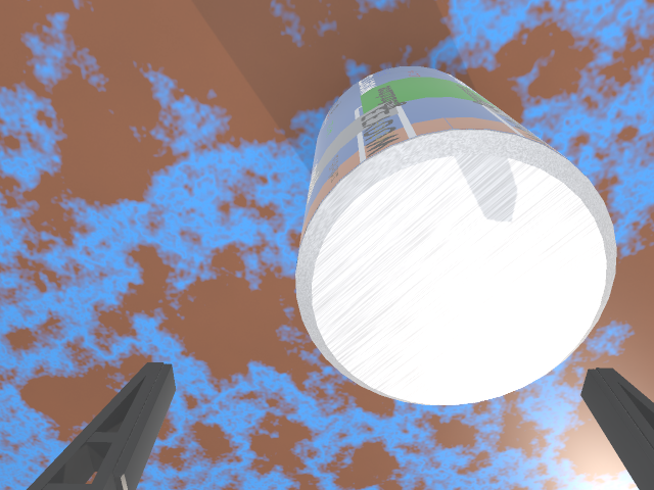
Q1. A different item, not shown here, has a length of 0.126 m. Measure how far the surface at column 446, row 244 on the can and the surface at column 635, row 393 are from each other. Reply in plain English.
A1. About 0.045 m, straight-line.

